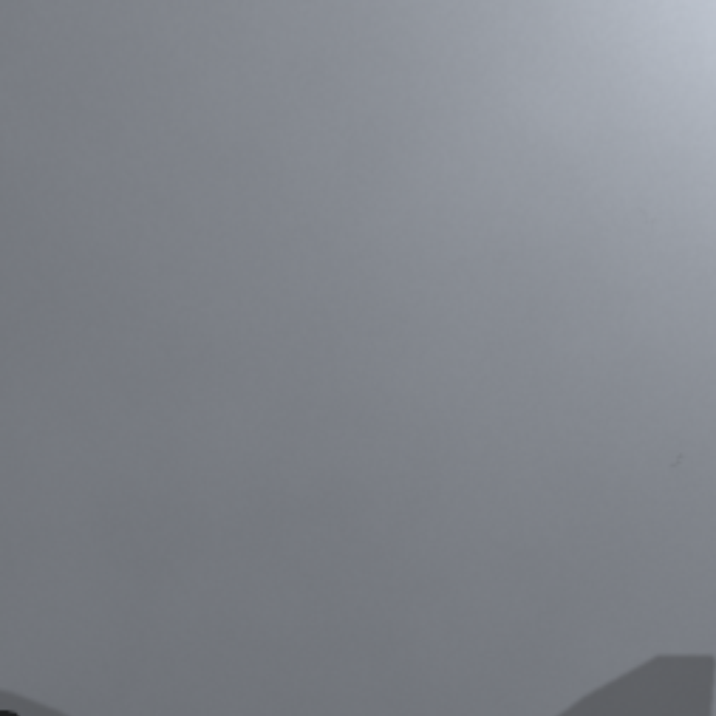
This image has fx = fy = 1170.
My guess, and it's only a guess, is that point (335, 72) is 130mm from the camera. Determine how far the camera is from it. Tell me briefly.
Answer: Along the camera's viewing axis, point (335, 72) is 144mm out.
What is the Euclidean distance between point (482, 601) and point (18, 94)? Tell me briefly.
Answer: In the real scene, point (482, 601) and point (18, 94) are separated by 89mm, point to point.
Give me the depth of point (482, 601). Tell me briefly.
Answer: Point (482, 601) has a depth from the camera of 159mm.
